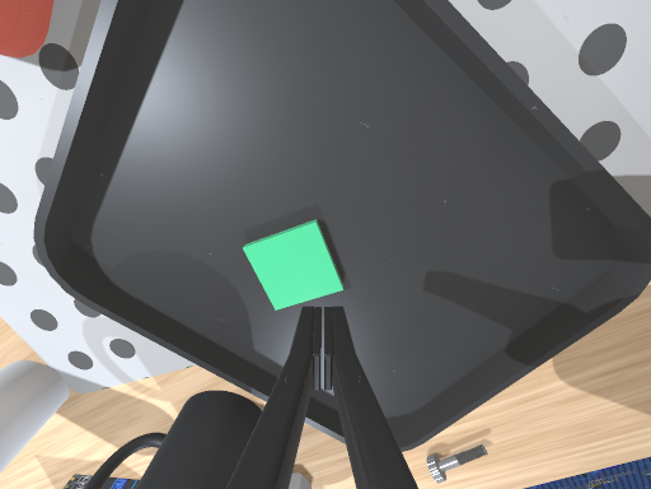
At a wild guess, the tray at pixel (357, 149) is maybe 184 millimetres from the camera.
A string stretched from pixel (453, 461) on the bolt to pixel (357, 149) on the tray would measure 281 millimetres.
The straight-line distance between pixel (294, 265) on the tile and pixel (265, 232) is 28 millimetres.
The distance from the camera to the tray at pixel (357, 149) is 142 millimetres.
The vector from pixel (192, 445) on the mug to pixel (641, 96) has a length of 343 millimetres.
